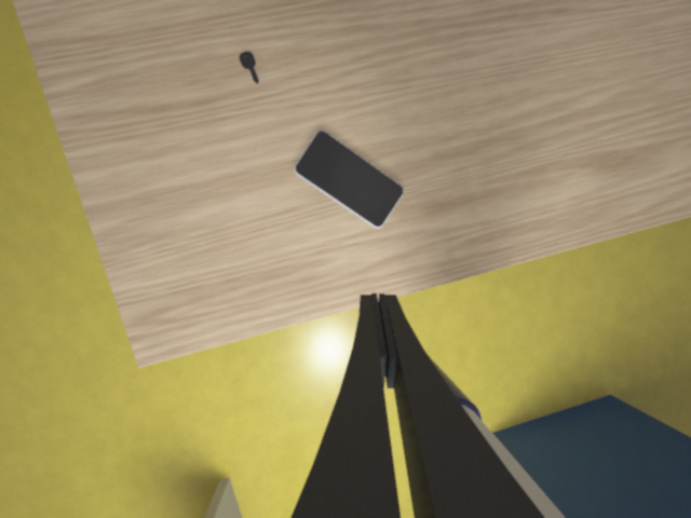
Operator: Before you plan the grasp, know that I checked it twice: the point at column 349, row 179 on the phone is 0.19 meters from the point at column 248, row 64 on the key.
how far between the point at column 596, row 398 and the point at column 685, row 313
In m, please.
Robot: About 0.519 meters.
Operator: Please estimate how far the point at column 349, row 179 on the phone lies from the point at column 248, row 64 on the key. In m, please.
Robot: 0.19 meters.
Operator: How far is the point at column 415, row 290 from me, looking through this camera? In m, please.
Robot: About 0.375 meters.
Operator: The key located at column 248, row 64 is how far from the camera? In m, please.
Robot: About 0.329 meters.
